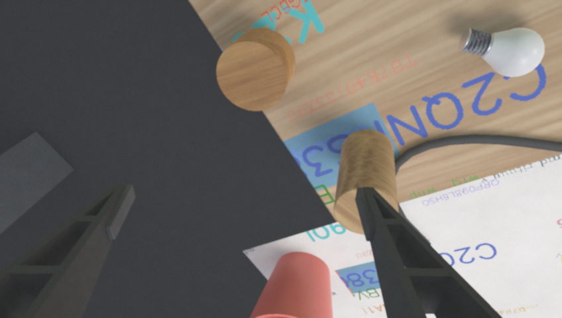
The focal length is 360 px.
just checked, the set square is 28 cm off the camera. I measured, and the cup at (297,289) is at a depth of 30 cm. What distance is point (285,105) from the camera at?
It's 26 cm away.
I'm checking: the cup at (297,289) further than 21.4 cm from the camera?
yes
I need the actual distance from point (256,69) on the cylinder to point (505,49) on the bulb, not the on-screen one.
It comes to 13.5 cm.
